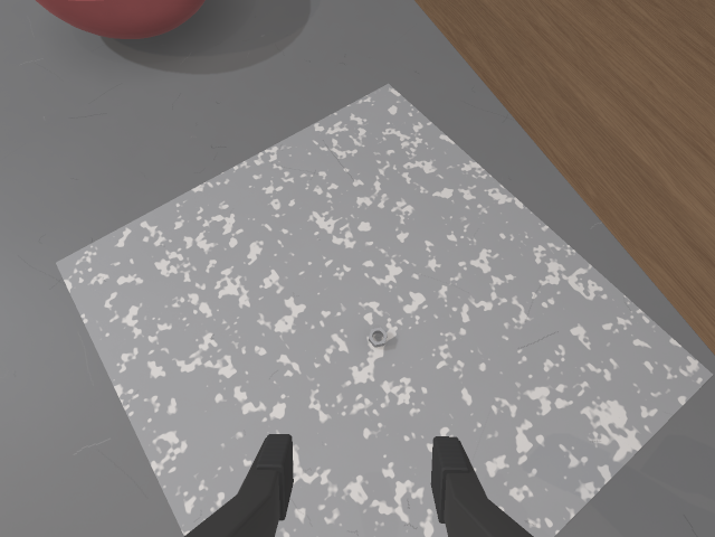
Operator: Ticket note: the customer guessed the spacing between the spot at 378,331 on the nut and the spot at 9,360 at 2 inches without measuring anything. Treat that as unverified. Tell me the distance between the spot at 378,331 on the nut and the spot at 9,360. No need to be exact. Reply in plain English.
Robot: Close to 8 inches.
